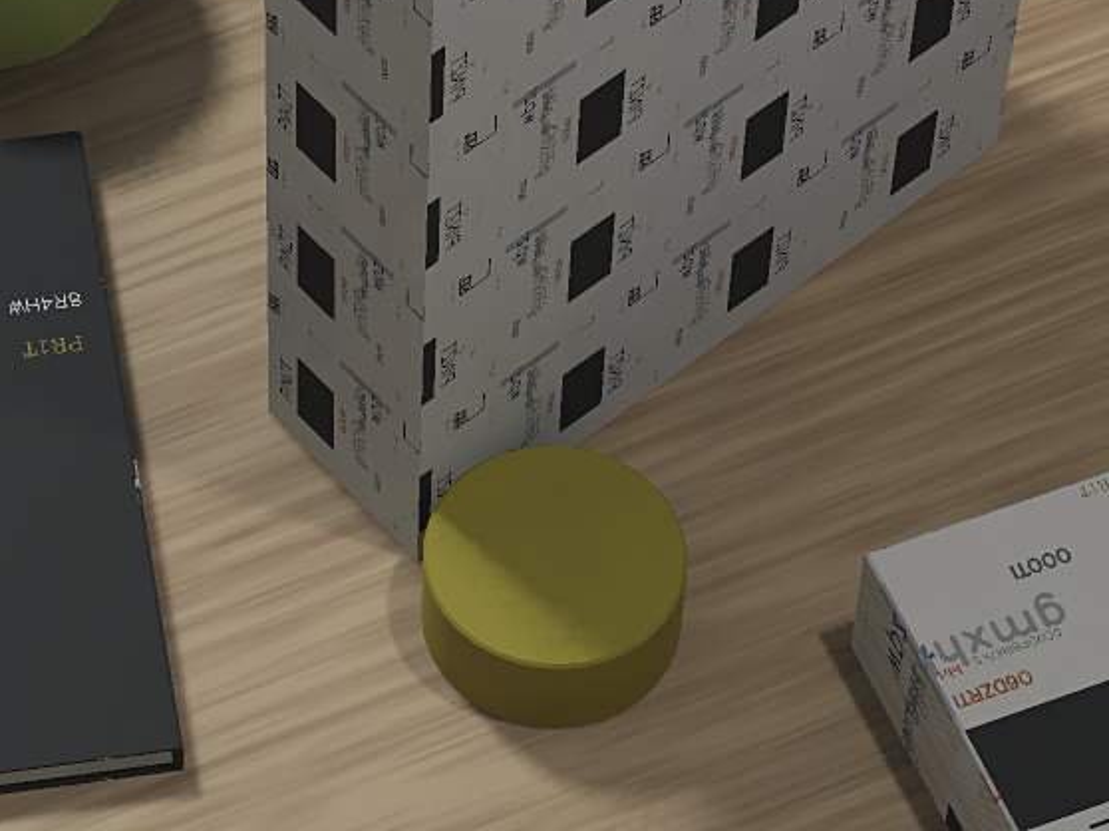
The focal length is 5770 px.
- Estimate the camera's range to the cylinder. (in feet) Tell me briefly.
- The camera is separated from the cylinder by 4.4 ft.
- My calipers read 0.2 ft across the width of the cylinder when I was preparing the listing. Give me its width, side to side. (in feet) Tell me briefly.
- The physical width of the cylinder comes out to 0.2 ft.
